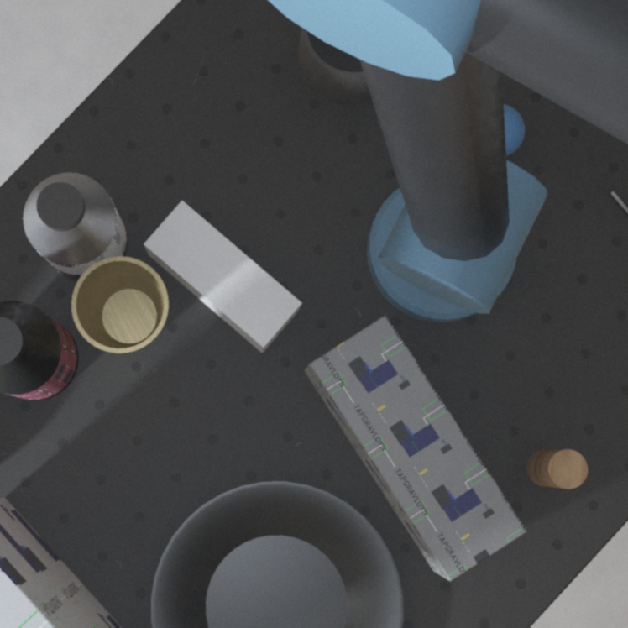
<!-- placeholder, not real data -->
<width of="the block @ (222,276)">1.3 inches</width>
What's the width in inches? 1.7 inches
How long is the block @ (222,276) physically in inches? Roughly 4.4 inches at its longest.
